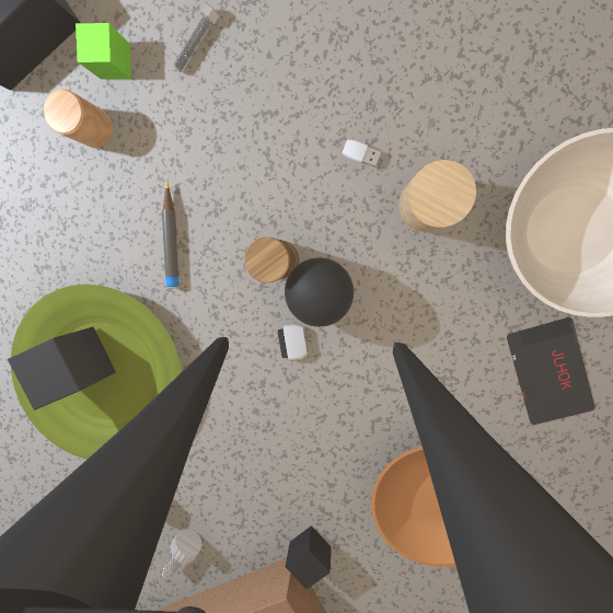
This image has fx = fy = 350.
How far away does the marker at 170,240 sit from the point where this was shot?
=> 317 mm.
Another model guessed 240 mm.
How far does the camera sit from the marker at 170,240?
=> 317 mm.
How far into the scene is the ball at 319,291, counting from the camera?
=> 263 mm.
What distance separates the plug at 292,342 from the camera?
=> 319 mm.
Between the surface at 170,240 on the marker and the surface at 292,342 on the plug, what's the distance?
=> 142 mm.
